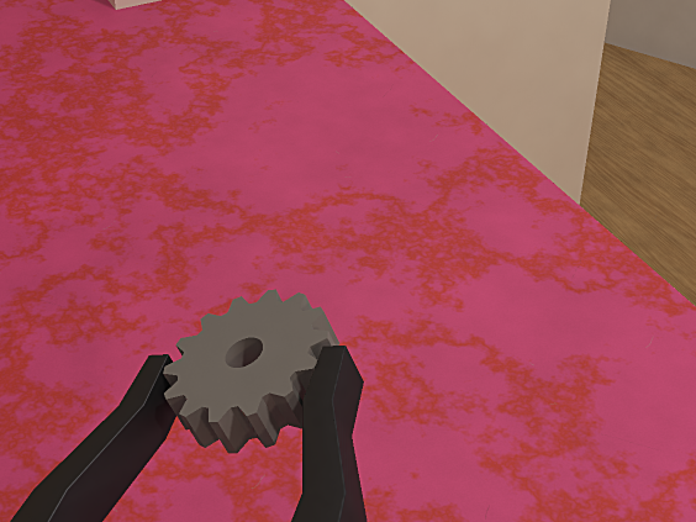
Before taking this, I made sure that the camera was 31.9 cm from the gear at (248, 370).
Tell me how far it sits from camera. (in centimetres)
31.9 cm
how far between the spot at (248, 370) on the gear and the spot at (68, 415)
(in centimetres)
19.1 cm
